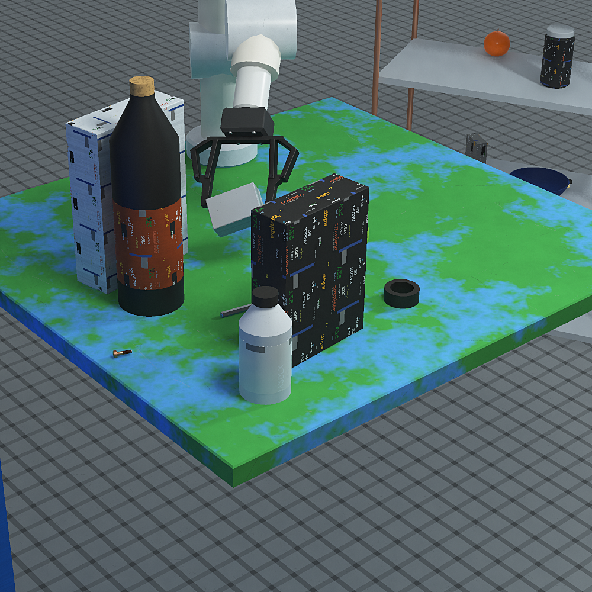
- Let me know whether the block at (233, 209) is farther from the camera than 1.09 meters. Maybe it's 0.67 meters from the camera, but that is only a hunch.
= yep
